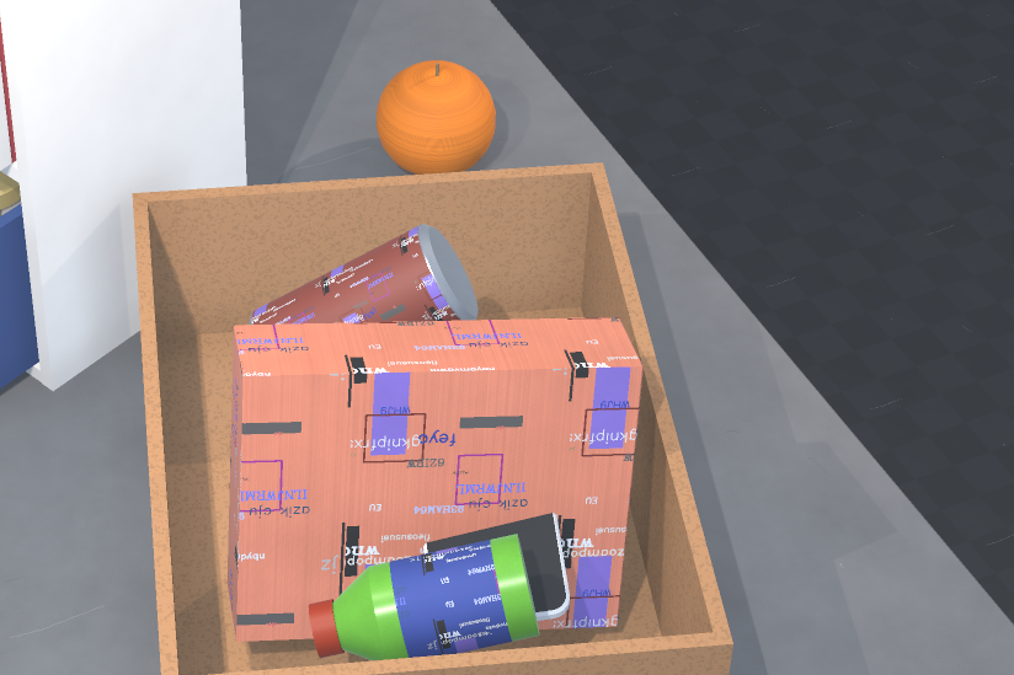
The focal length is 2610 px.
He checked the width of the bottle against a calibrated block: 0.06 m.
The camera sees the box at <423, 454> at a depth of 1.63 m.
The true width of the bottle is 0.06 m.
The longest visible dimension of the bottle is 0.13 m.
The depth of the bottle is 1.57 m.
